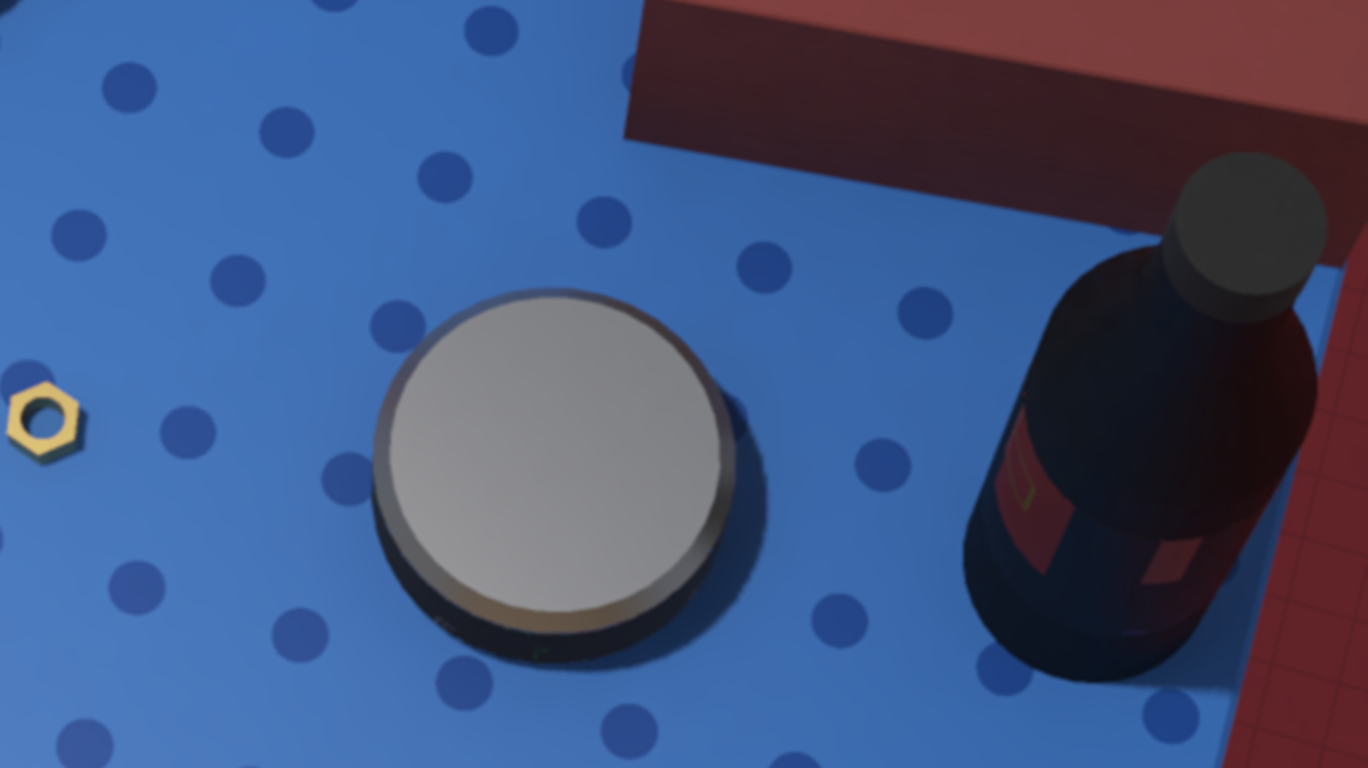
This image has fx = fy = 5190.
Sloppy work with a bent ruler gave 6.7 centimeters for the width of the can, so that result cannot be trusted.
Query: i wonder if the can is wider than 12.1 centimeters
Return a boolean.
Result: false
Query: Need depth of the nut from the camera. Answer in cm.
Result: roughly 124.2 centimeters
